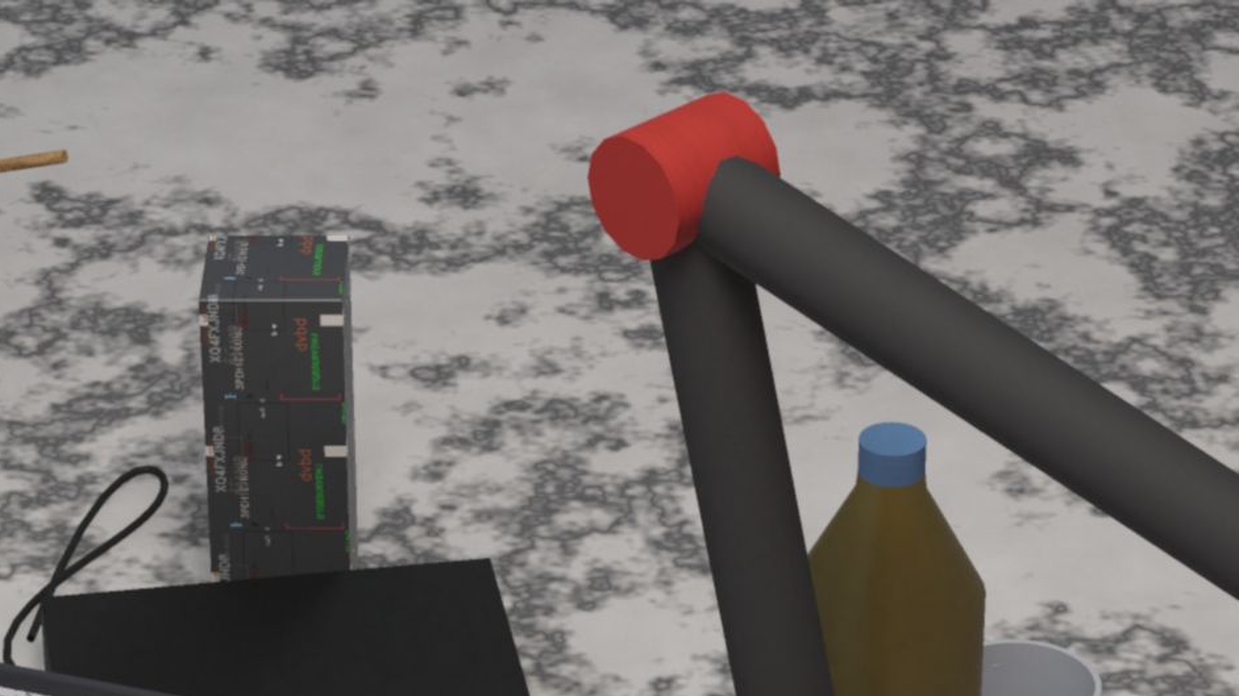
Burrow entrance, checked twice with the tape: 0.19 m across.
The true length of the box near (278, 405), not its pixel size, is 0.18 m.
